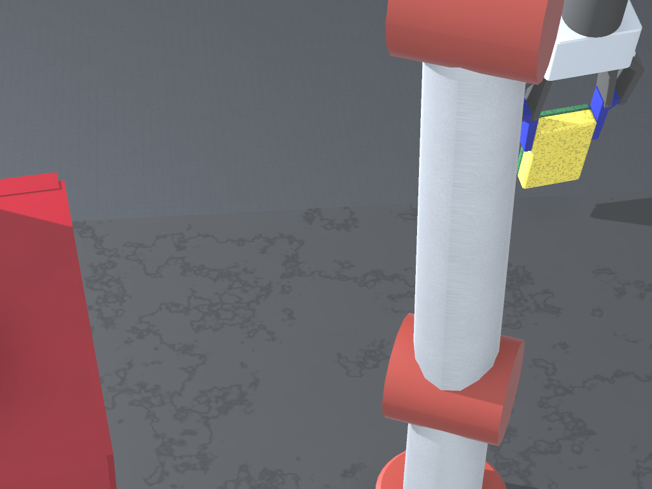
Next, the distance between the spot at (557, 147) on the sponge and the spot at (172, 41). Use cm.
185.2
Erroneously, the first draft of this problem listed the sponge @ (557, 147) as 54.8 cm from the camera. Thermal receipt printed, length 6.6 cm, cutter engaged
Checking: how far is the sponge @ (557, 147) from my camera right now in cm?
146.5
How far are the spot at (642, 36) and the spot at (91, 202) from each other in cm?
124.6
